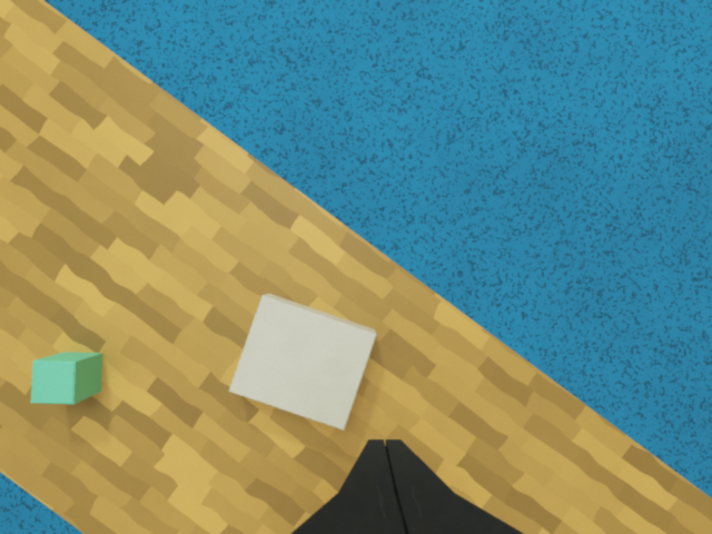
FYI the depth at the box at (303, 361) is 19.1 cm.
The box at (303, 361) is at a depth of 19.1 cm.
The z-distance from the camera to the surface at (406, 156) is 21.4 cm.
